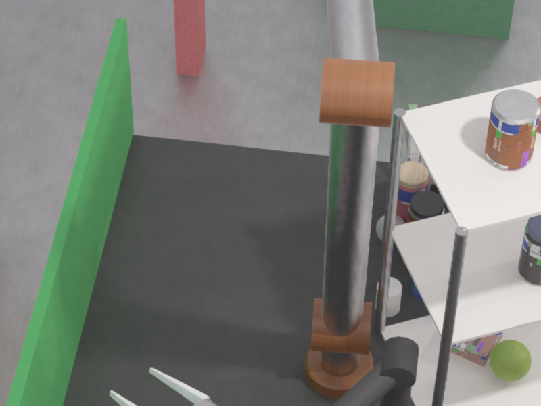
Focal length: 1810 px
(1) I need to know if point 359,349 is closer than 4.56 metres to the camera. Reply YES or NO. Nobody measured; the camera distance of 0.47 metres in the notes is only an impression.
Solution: YES
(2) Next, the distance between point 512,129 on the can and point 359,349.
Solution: roughly 0.56 metres
